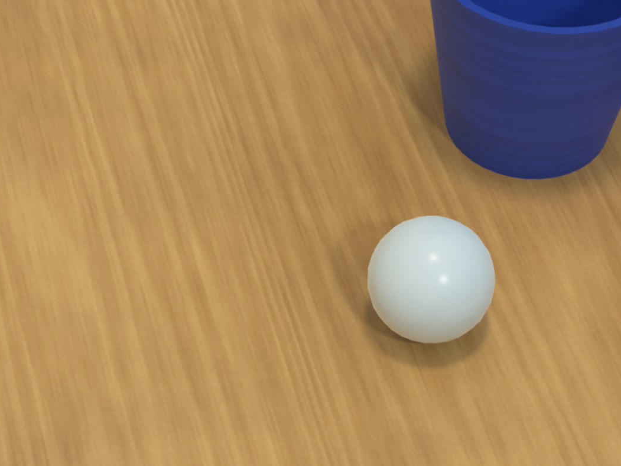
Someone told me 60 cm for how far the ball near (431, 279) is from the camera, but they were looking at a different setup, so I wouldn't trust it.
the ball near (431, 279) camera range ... 57.2 cm
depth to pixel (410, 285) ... 57.3 cm
